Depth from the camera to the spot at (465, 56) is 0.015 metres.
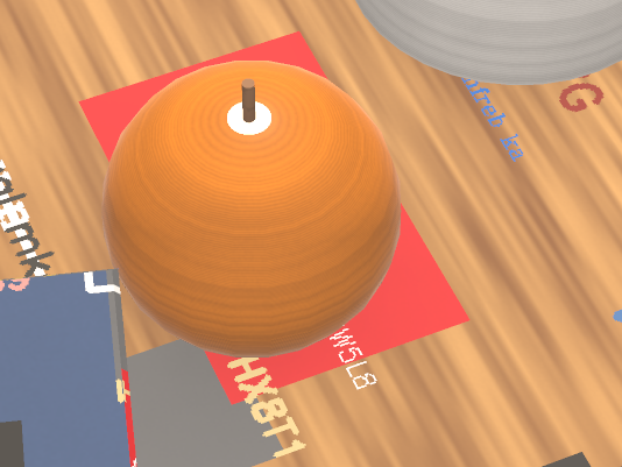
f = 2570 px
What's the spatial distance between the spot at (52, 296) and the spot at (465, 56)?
0.26 metres.
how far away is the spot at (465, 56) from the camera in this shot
I think there's been a mix-up: it looks like 0.58 metres, not 0.015 metres.
